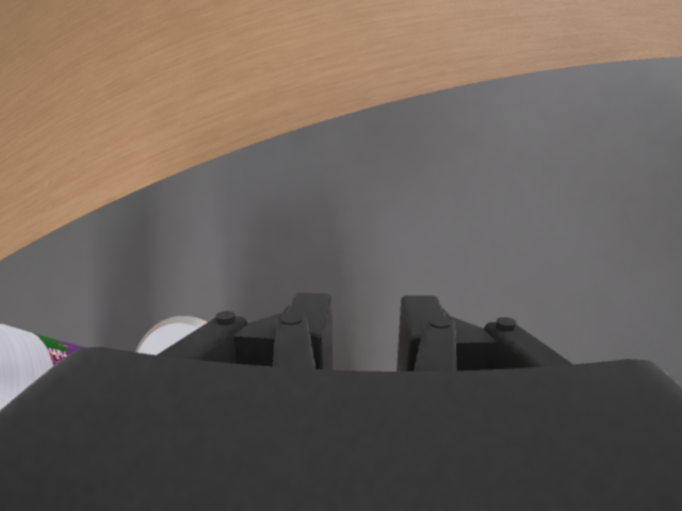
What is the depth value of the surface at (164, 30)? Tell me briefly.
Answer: About 1.371 m.
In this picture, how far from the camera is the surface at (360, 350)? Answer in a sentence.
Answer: It's roughly 0.276 m from the lens.
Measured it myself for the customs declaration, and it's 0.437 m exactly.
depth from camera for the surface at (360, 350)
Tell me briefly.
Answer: According to the information above, 0.437 m.
